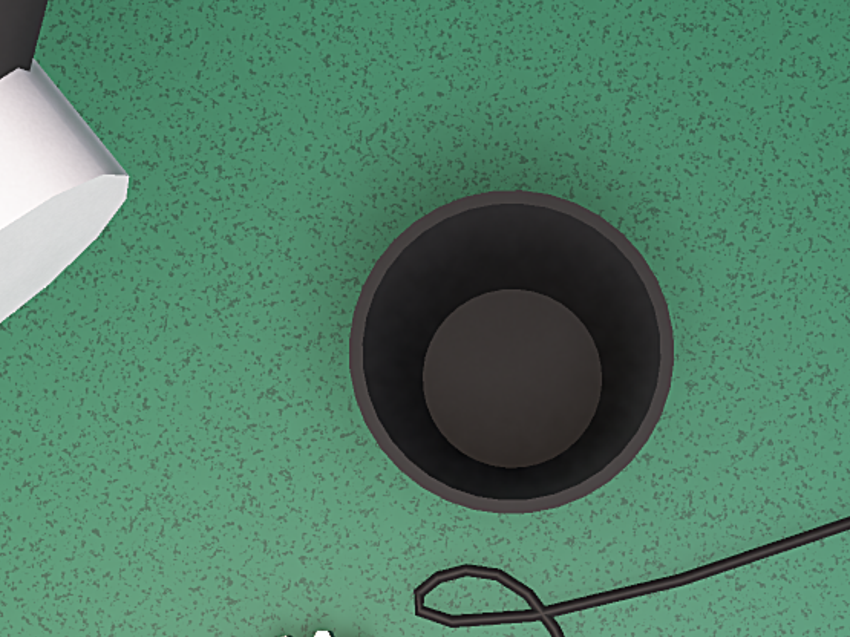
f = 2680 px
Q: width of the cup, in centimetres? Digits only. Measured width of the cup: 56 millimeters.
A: 5.6
